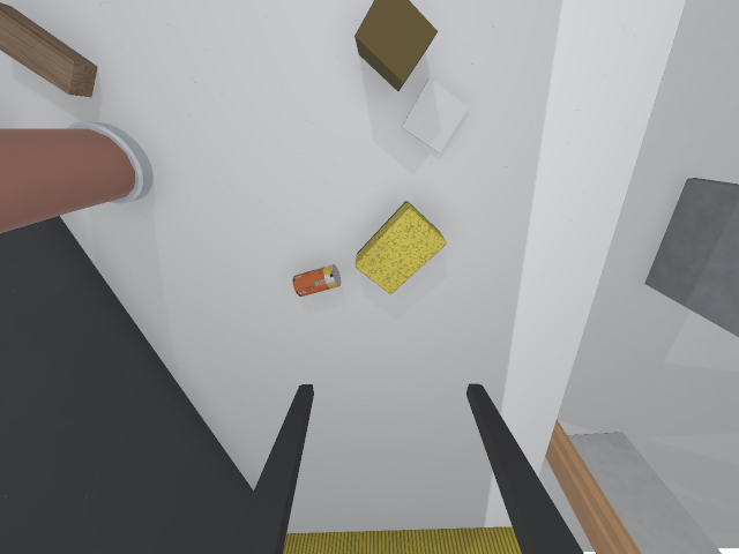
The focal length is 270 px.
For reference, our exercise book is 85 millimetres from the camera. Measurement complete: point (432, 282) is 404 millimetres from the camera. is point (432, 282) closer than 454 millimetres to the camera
Yes

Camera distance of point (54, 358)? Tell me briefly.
Depth: 344 millimetres.

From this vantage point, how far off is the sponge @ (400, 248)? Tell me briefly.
335 millimetres from the camera.

